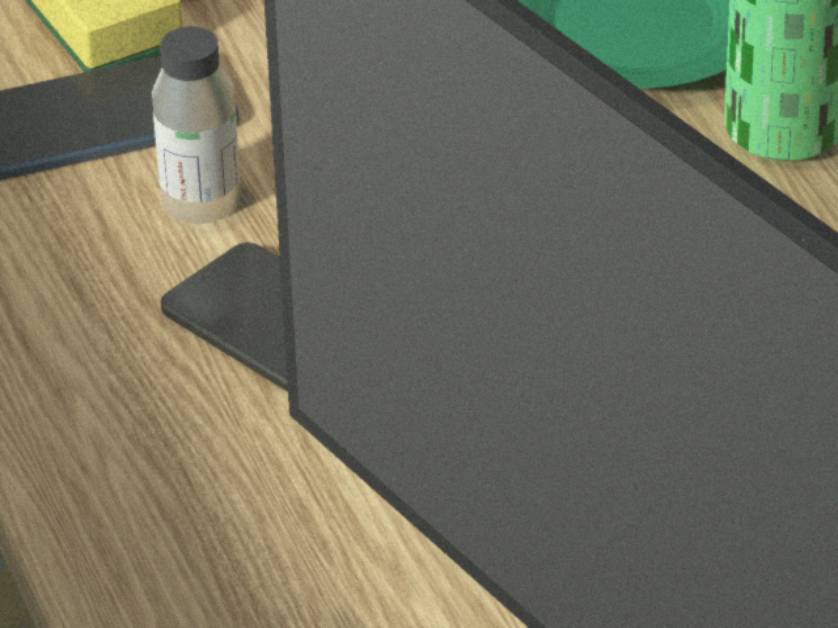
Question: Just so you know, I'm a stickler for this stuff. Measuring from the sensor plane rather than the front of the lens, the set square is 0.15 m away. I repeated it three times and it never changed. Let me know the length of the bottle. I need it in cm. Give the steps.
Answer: Distance from the camera ~ 186.9 cm
Opposite edges: (187, 26), (203, 223)
Apparent span = sqrt((203 - 187)**2 + (223 - 26)**2) = 198 px
Focal length ~ 3560 px
True span = distance from the camera * apparent span / focal length = 186.9 * 198 / 3560 = 10.4 cm
